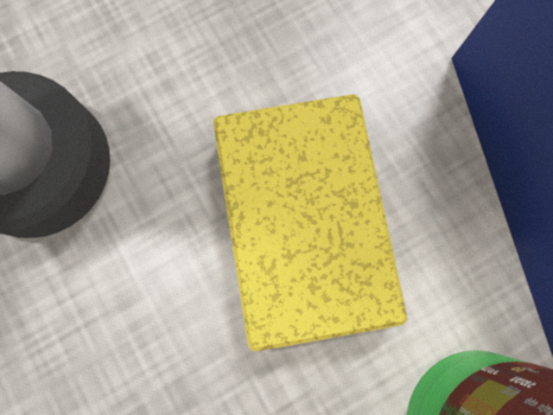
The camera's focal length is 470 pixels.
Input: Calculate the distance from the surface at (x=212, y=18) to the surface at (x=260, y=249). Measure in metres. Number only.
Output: 0.145
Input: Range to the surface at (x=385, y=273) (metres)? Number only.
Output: 0.216
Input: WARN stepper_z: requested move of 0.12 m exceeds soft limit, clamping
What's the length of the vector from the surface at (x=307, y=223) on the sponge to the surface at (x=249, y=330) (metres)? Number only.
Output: 0.056
